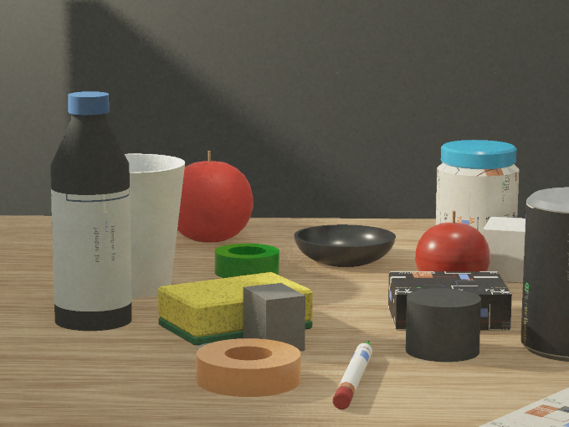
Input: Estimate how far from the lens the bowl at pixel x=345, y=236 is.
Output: Roughly 57.3 inches
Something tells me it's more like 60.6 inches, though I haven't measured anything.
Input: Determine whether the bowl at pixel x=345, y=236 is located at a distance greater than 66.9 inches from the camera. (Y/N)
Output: N
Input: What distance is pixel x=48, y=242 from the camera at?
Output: Roughly 58.6 inches
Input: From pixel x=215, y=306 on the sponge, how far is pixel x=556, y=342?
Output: Roughly 9.5 inches
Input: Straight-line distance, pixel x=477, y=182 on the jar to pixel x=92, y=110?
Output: Roughly 14.6 inches
